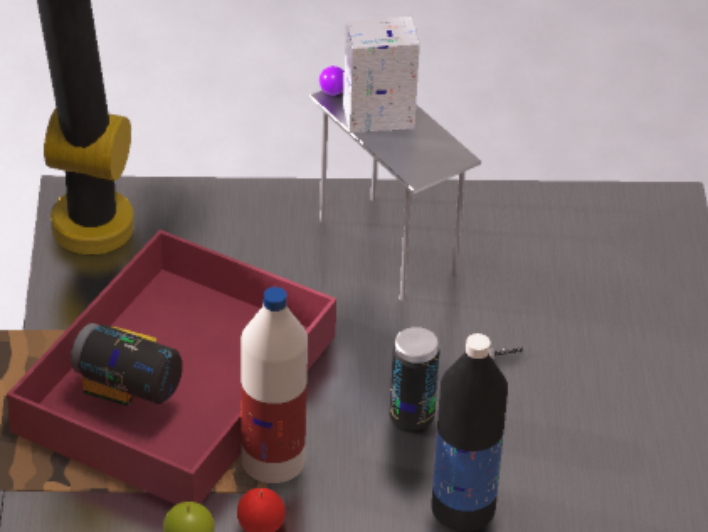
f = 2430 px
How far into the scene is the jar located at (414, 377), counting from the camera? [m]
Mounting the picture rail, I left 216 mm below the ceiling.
3.34 m.
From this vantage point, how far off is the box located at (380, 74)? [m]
3.47 m.
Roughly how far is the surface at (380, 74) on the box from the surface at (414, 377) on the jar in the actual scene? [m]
0.45 m.
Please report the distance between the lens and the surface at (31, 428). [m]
3.36 m.
